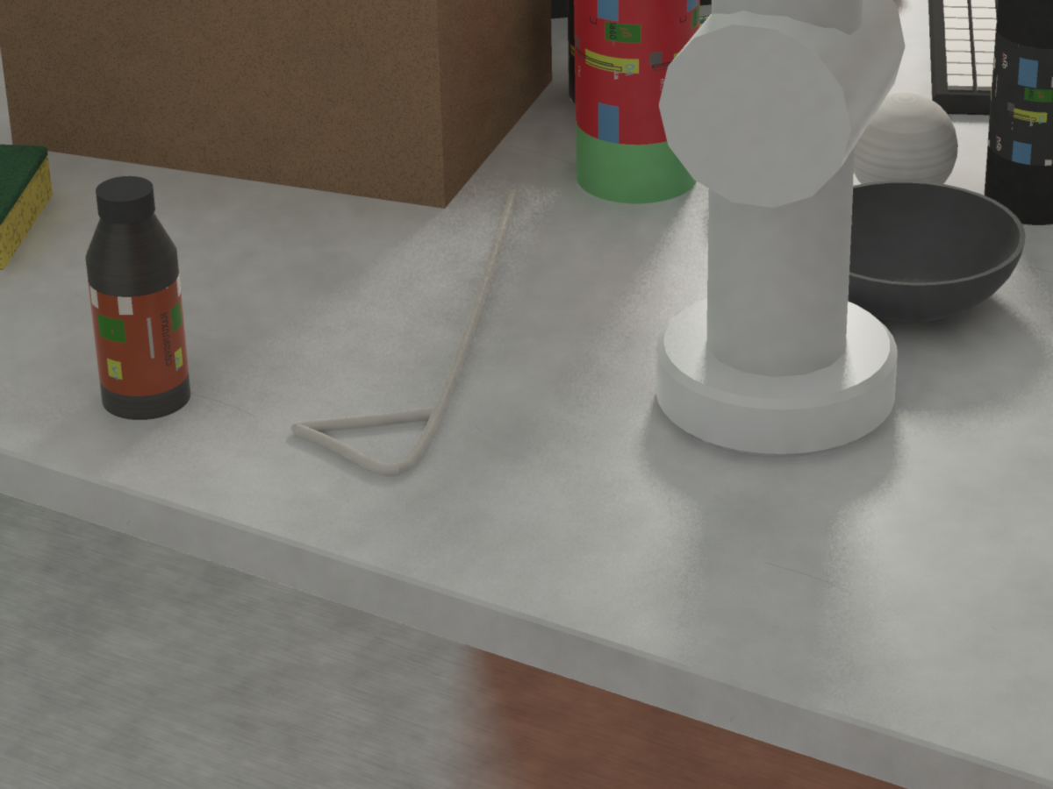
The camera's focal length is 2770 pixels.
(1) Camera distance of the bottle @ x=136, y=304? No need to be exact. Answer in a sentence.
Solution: Along the camera's viewing axis, the bottle @ x=136, y=304 is 146 cm out.
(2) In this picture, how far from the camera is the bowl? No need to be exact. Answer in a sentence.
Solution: The bowl sits 162 cm from the camera.
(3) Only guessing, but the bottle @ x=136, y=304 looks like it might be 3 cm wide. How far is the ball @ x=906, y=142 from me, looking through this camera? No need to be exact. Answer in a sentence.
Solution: The distance from the camera to the ball @ x=906, y=142 is 166 cm.
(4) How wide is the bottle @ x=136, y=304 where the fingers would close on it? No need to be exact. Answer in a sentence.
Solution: The span of the bottle @ x=136, y=304 from edge to edge is 5 cm.
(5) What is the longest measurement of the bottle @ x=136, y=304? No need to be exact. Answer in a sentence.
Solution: The longest visible dimension of the bottle @ x=136, y=304 is 13 cm.
